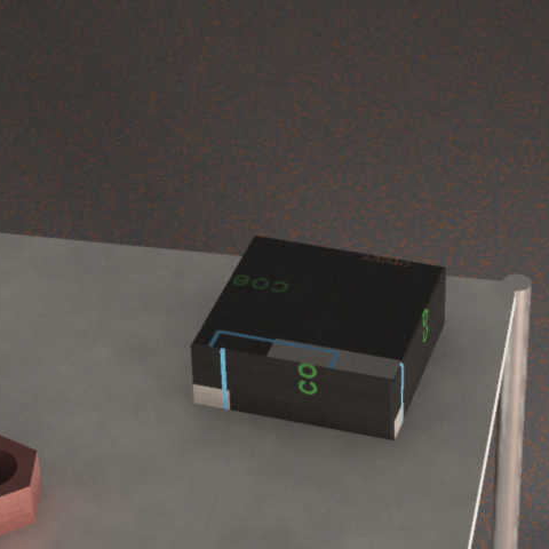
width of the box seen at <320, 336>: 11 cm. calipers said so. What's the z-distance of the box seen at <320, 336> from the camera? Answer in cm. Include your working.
Physical span ≈ 11.0 cm (as stated)
Edge pixels: (210, 314), (430, 356)
Span in pixels = sqrt((430 - 210)^2 + (356 - 314)^2) = 224 px
Focal length ≈ 2090 px
Depth = focal length * physical span / span in pixels = 2090 * 11.0 / 224 = 102.6 cm
